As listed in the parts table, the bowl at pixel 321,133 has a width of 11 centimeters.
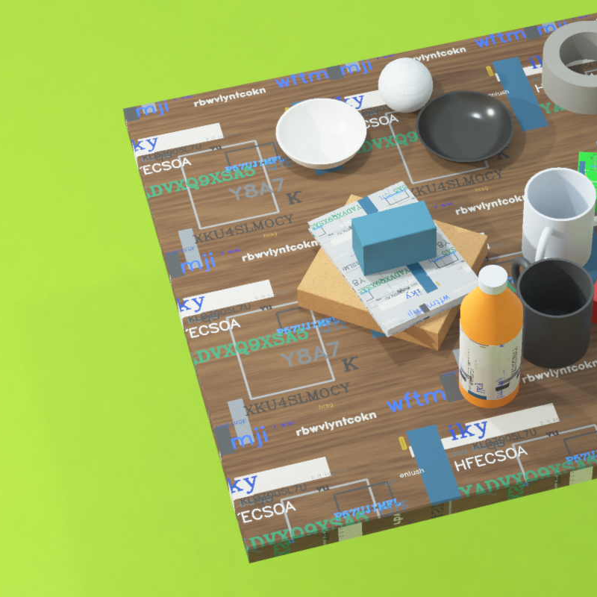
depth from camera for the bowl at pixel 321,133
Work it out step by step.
True size: about 11.0 cm (from the question)
Edges: (276, 133), (366, 133)
Size in pixels = 366 - 276 = 90 px
Focal length: about 2230 px
Distance from the camera = focal length * true size / size in pixels = 2230 * 11.0 / 90 = 272.6 cm
